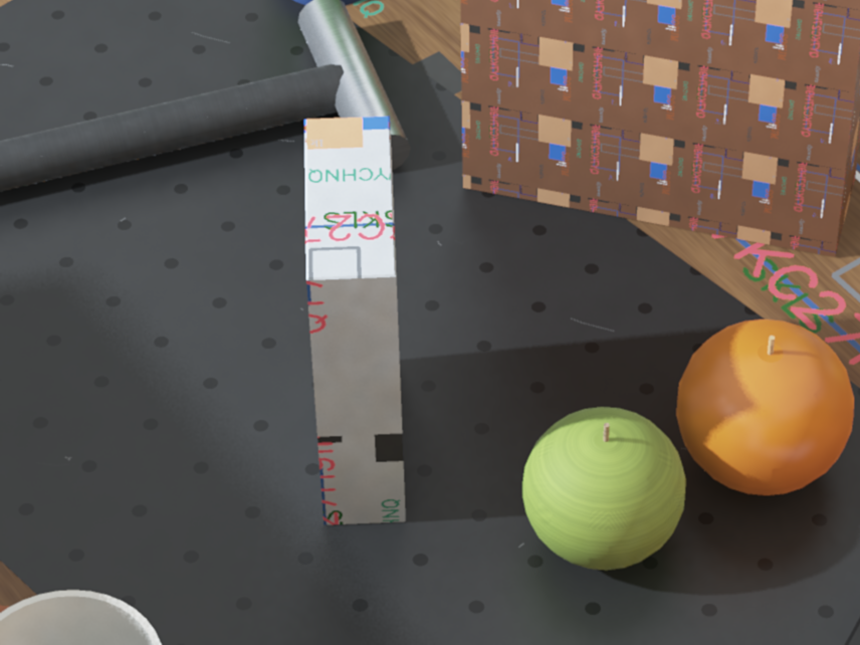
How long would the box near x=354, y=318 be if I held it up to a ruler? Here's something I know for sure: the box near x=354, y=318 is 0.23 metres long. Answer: 0.23 metres
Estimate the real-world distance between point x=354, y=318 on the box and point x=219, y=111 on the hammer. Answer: ~0.35 metres
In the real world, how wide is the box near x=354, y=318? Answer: ~0.04 metres
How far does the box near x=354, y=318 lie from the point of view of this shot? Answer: ~1.54 metres
